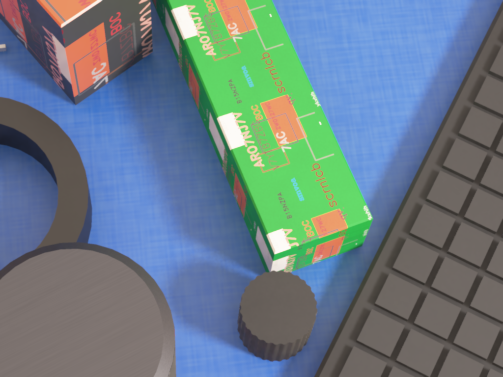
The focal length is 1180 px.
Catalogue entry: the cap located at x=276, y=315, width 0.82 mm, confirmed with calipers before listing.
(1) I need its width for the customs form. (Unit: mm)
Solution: Roughly 33 mm. The 0.82 mm figure must have the wrong number or unit.
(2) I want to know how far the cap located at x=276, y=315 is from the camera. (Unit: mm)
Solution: ~504 mm
